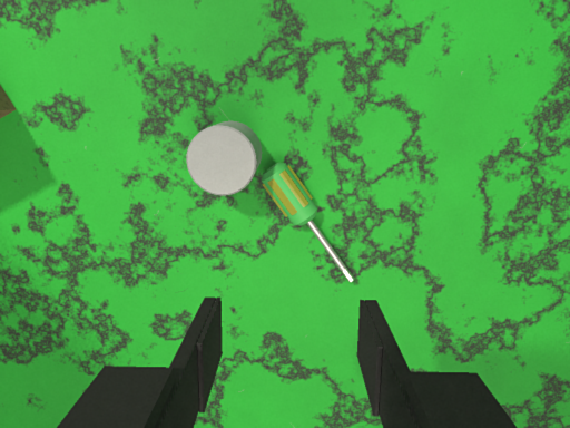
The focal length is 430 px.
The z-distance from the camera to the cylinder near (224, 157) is 235 millimeters.
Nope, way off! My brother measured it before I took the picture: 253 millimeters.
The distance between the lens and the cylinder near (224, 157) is 253 millimeters.
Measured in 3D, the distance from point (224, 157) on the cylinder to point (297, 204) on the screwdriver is 60 millimeters.
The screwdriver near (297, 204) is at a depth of 284 millimeters.
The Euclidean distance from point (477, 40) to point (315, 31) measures 102 millimeters.
